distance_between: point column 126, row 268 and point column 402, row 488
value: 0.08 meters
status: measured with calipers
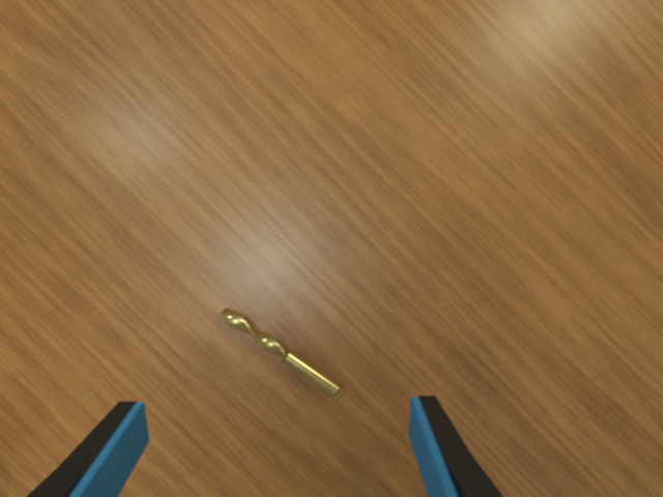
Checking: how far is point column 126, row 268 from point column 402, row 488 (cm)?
8
